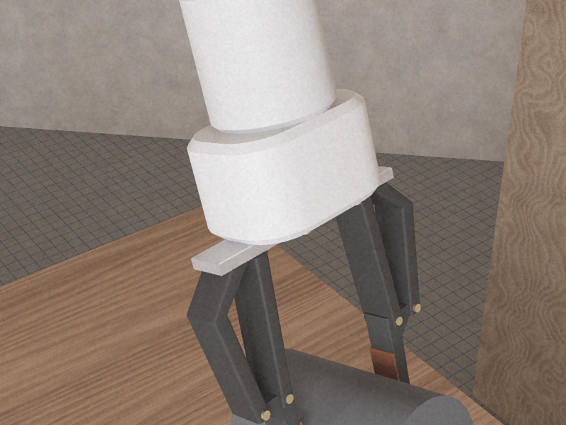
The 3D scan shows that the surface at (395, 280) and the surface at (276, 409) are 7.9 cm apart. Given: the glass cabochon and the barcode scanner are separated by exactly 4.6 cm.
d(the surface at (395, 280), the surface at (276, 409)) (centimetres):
7.9
